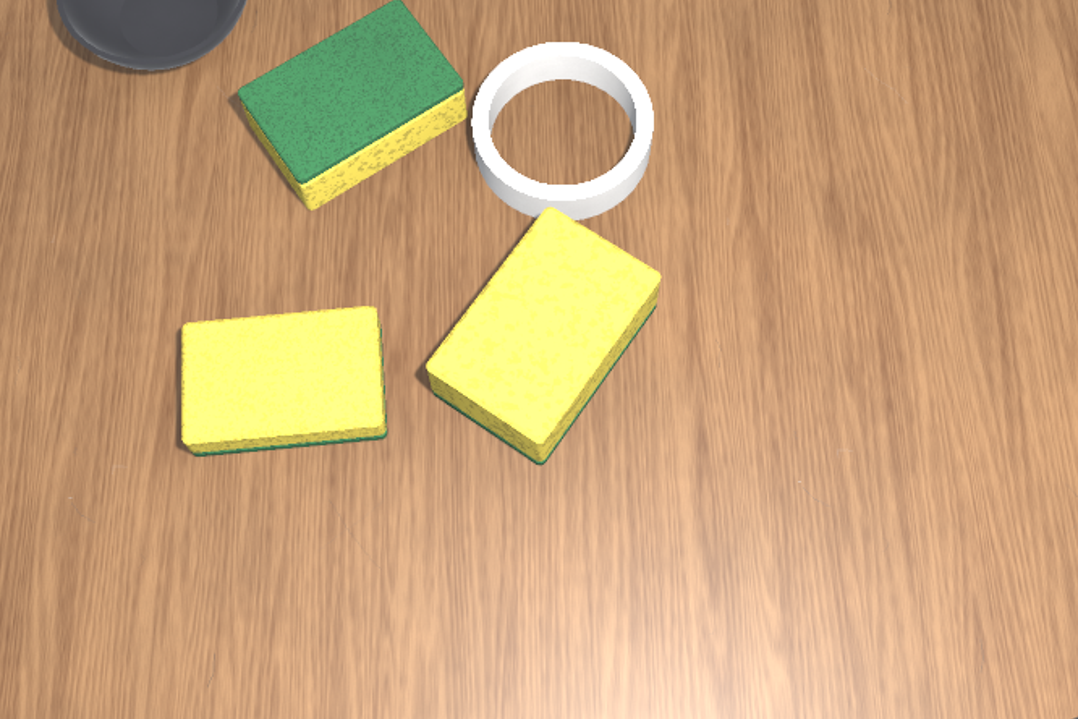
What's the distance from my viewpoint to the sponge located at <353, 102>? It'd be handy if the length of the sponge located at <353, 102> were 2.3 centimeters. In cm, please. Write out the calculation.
Physical span: about 10.2 cm
Edges: (269, 153), (439, 50)
Span in pixels = sqrt((439 - 269)^2 + (153 - 50)^2) = 199 px
Focal length: about 1440 px
Depth = focal length * physical span / span in pixels = 1440 * 10.2 / 199 = 73.8 cm
